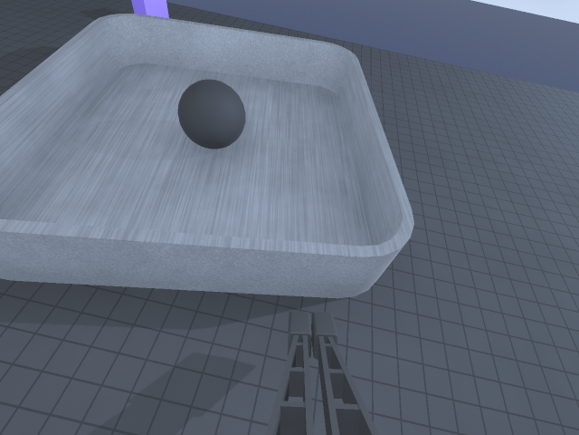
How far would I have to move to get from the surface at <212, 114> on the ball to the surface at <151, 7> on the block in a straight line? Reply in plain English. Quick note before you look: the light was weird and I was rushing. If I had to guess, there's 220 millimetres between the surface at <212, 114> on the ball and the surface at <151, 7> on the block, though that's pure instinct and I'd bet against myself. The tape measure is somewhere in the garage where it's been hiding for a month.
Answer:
About 302 millimetres, straight-line.
